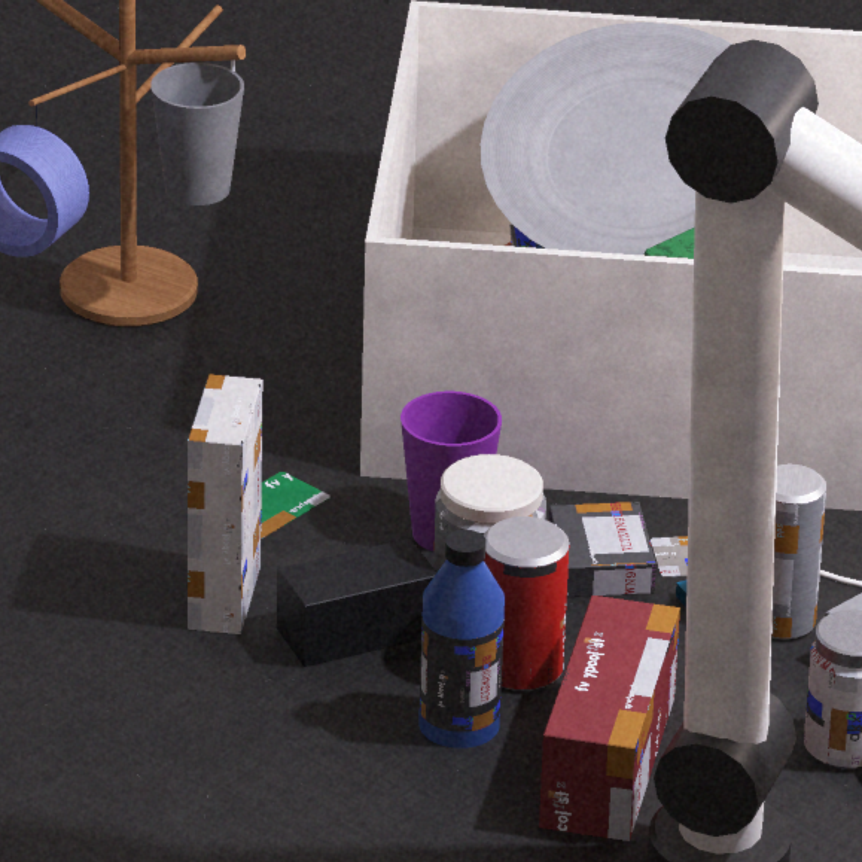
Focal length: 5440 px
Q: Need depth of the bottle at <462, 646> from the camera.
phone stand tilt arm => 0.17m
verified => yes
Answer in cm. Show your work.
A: Actual span ≈ 6.1 cm
Edge pixels: (421, 637), (503, 640)
Span in the image = √((503 - 421)² + (640 - 637)²) = 82 px
Distance = focal length × actual span / span in the image = 5440 × 6.1 / 82 = 404.7 cm
